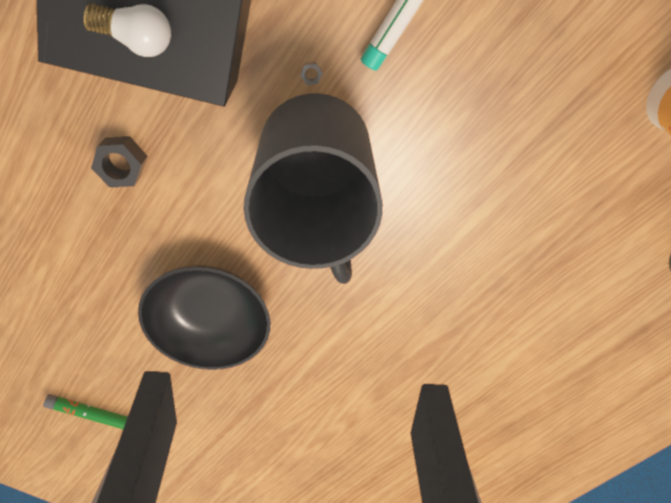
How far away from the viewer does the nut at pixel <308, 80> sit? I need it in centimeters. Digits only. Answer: 35.6
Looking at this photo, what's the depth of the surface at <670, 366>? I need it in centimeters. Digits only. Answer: 51.1
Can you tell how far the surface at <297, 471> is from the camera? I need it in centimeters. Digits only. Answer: 59
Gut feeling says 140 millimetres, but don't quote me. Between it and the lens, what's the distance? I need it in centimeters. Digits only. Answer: 59
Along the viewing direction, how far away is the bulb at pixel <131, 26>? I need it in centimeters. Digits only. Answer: 26.3
